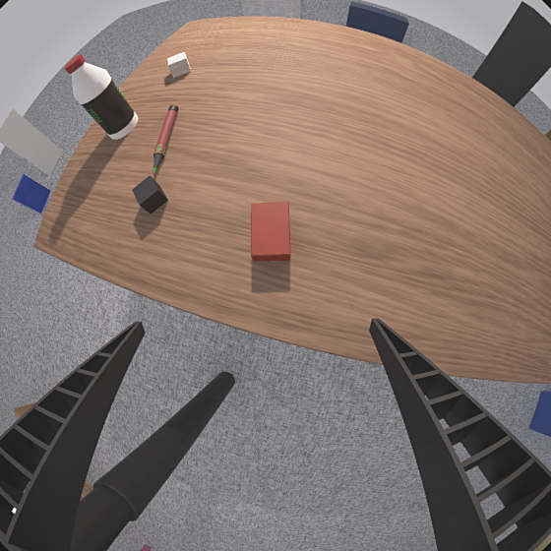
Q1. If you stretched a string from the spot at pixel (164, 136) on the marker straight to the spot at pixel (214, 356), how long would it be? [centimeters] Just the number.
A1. 96.6

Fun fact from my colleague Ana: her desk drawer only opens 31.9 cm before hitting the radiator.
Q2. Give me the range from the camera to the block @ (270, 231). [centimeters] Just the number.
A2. 23.5

